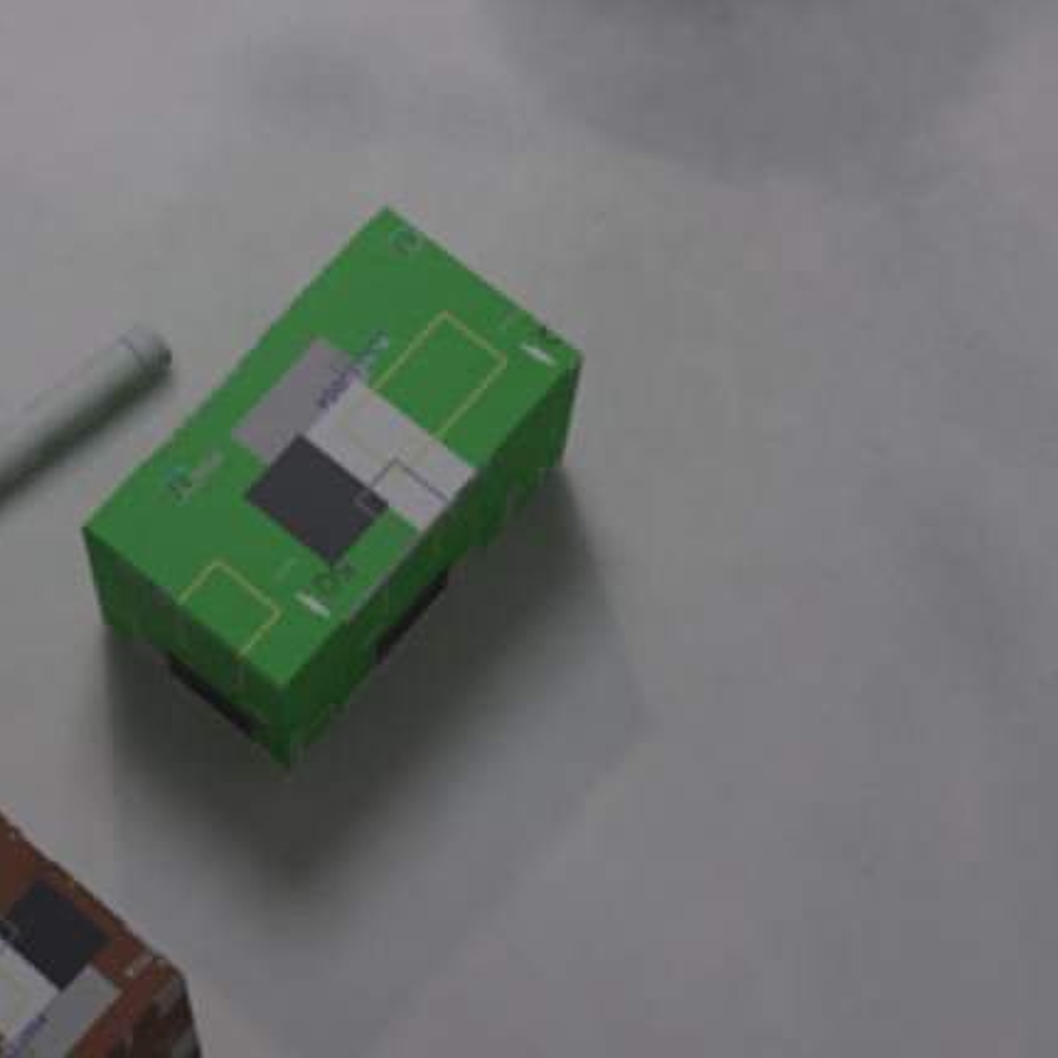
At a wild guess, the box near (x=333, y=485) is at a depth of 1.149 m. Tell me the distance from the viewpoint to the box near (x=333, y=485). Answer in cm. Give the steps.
Physical size ≈ 14.0 cm
Edges: (165, 672), (499, 294)
Size in pixels = sqrt((499 - 165)^2 + (672 - 294)^2) = 504 px
Focal length ≈ 2880 px
Distance from the camera = focal length * physical size / size in pixels = 2880 * 14.0 / 504 = 80.0 cm
